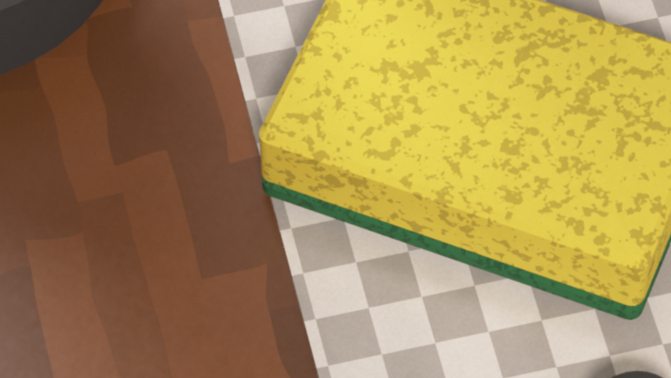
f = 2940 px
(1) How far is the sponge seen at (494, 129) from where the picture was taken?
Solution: Around 739 mm
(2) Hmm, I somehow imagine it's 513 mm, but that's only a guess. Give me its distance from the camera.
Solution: Around 739 mm
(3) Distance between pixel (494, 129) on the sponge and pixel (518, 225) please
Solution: Around 28 mm
